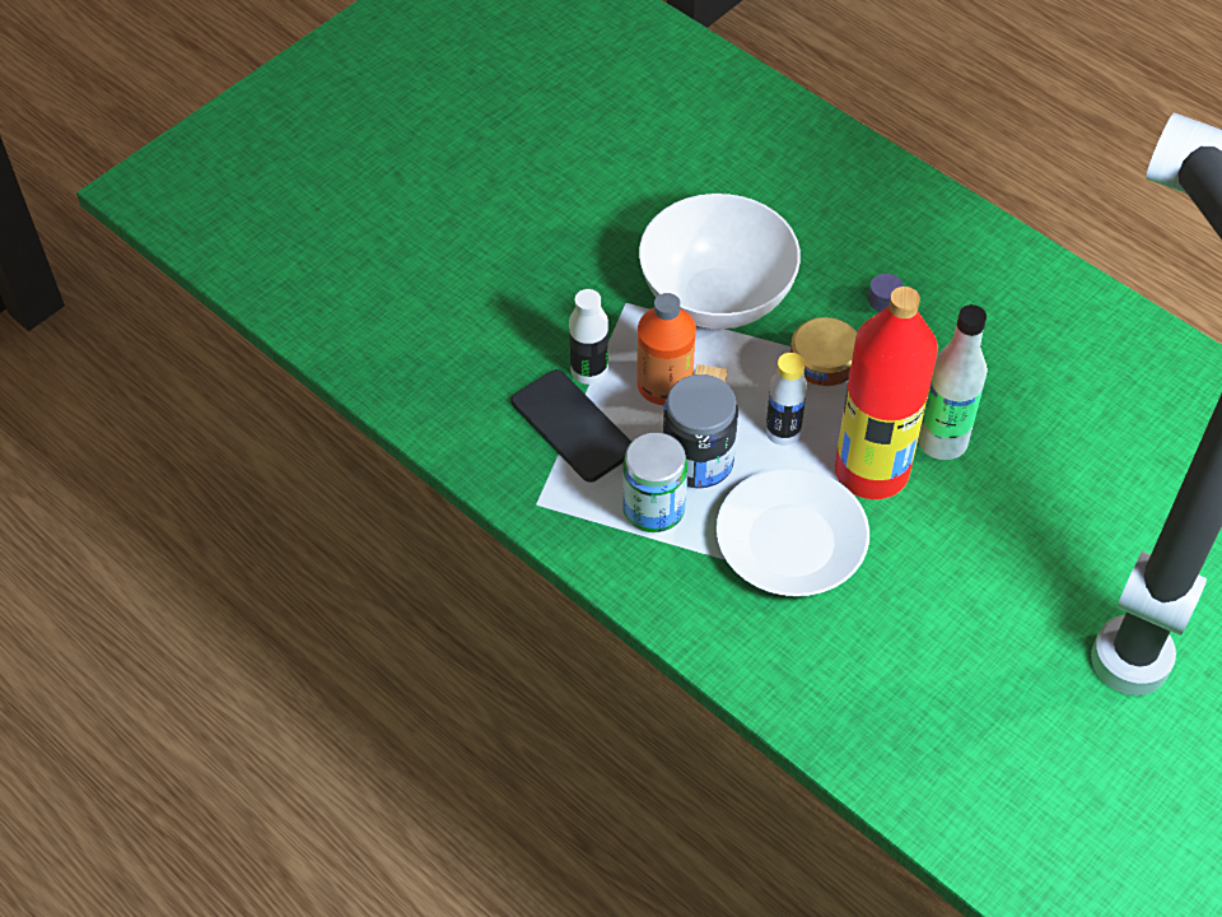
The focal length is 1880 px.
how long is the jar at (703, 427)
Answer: 13 centimetres
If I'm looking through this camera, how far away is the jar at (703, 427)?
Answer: 209 centimetres
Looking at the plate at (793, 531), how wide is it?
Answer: 17 centimetres
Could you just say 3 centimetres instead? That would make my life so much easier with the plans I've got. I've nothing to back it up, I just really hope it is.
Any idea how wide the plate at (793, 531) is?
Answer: 17 centimetres
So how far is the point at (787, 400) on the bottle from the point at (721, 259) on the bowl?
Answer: 30 centimetres
